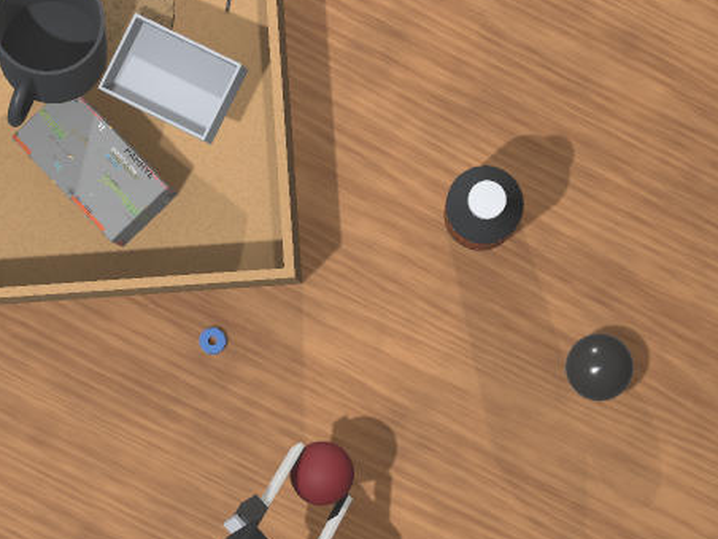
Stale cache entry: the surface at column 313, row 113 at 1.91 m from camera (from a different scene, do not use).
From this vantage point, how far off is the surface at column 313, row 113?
around 1.83 m

